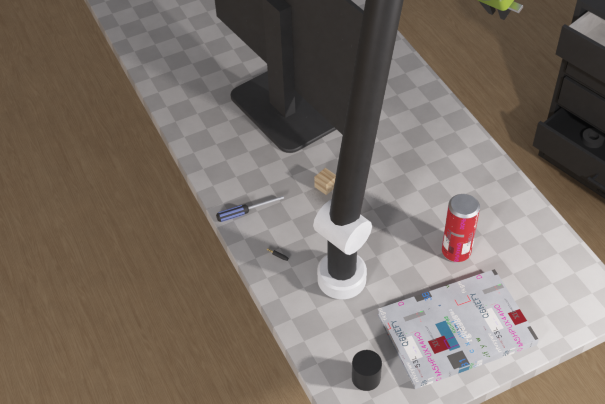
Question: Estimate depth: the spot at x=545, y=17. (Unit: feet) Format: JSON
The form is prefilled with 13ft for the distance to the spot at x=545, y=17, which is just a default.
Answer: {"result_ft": 11}

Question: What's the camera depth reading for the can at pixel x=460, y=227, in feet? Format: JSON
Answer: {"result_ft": 5}

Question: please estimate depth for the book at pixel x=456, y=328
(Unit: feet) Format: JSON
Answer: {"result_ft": 5}

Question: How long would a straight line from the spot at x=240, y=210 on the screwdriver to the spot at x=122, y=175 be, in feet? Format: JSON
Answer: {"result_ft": 4}

